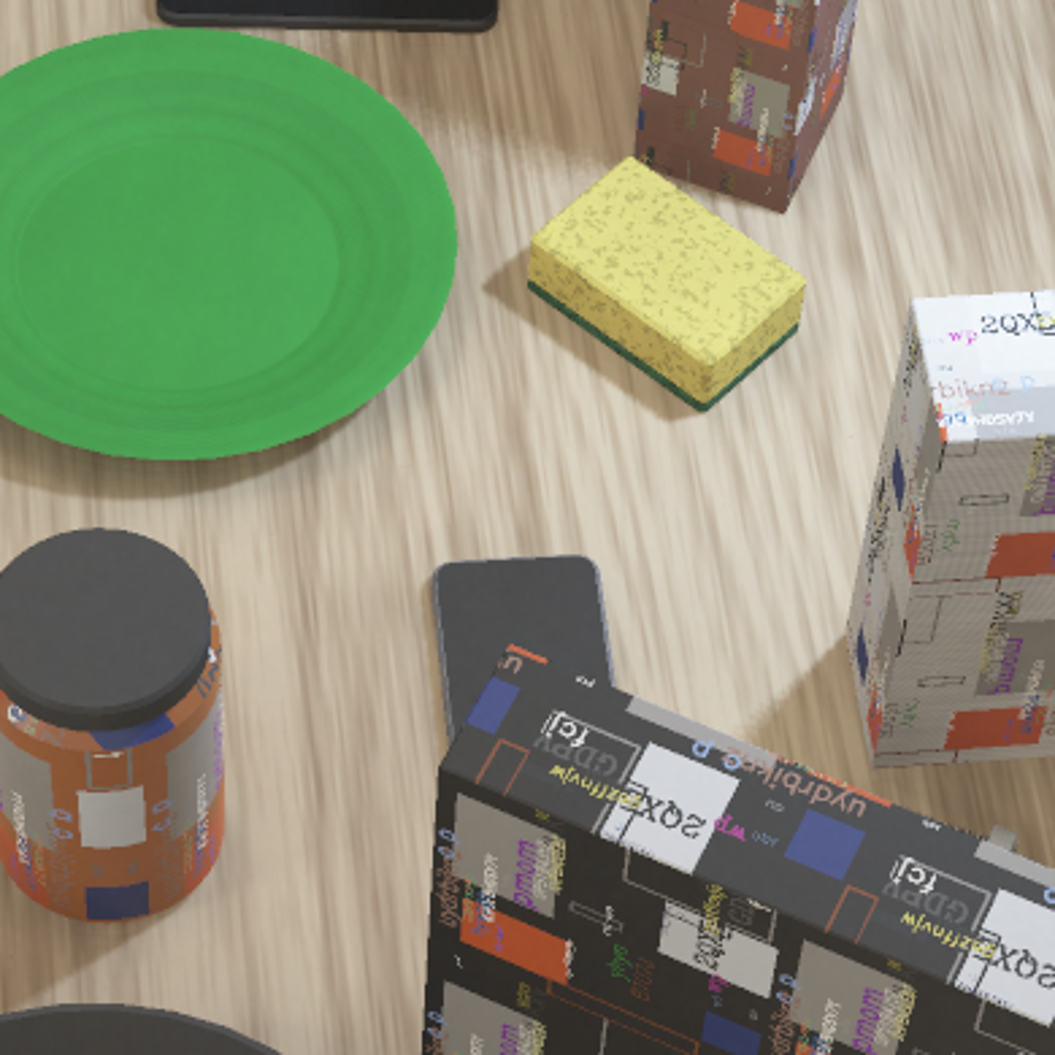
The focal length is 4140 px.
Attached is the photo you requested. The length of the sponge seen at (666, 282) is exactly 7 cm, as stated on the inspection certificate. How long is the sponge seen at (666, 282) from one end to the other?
7 cm
